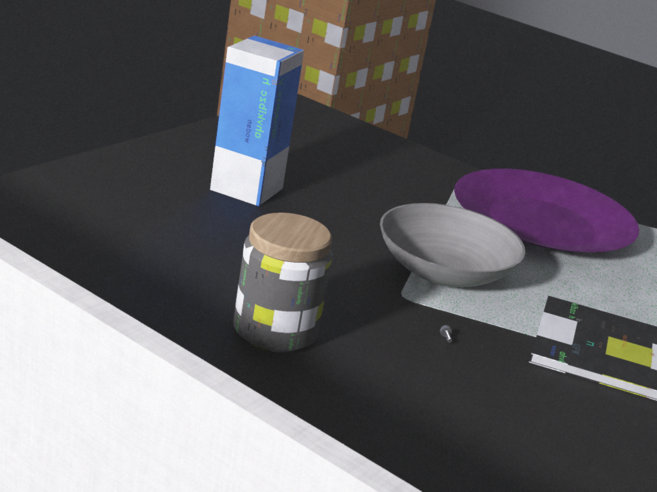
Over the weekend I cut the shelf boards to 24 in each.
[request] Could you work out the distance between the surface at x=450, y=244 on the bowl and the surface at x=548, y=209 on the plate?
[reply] Roughly 8.9 in.
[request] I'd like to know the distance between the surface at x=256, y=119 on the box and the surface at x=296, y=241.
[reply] Roughly 12.9 in.
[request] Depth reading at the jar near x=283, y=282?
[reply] Roughly 41.2 in.
